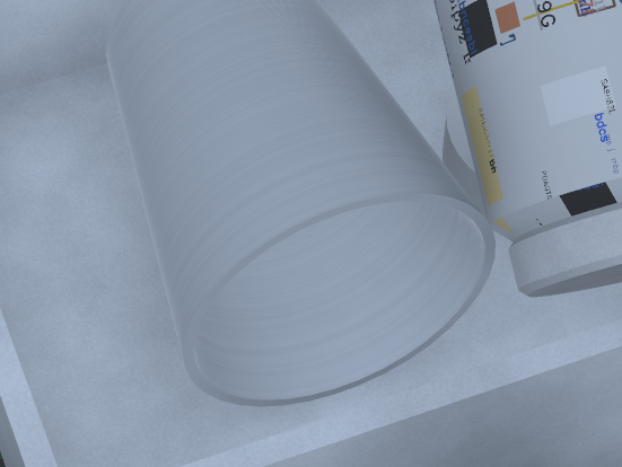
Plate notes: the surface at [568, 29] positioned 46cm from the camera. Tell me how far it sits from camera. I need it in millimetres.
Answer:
460
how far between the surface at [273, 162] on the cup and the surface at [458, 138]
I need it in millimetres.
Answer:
96
